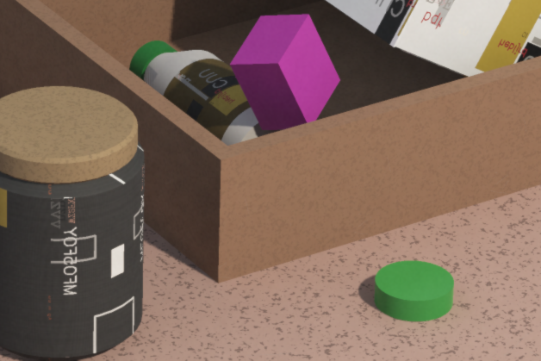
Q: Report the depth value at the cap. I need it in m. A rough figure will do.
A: 2 m
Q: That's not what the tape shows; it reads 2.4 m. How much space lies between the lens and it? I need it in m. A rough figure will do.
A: 2.4 m
